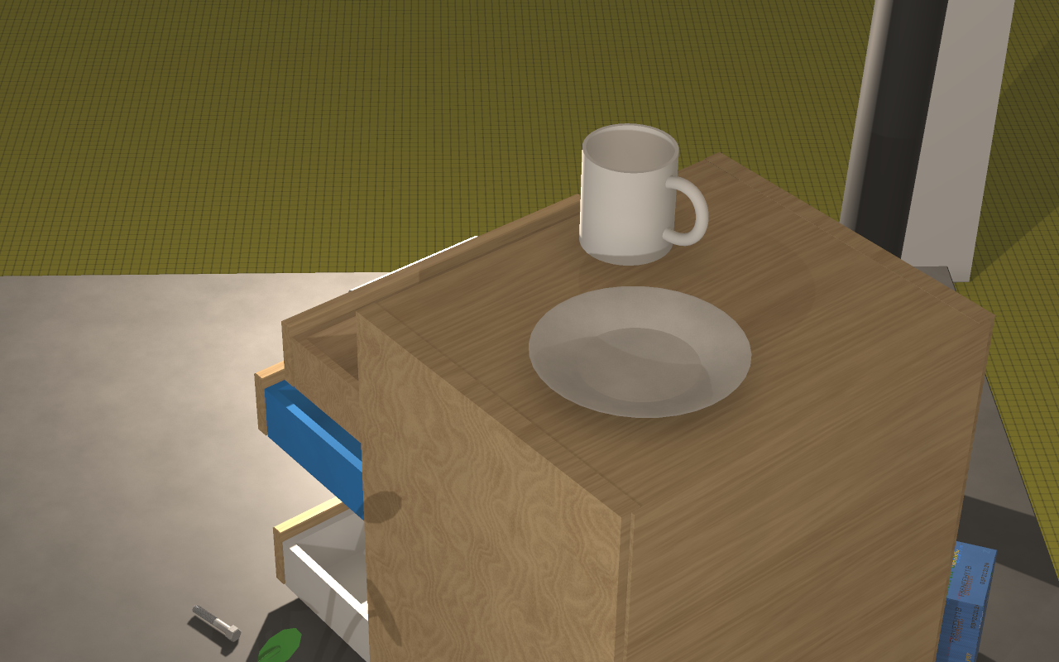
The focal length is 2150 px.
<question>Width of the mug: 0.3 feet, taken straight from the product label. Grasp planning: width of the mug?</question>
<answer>0.3 feet</answer>
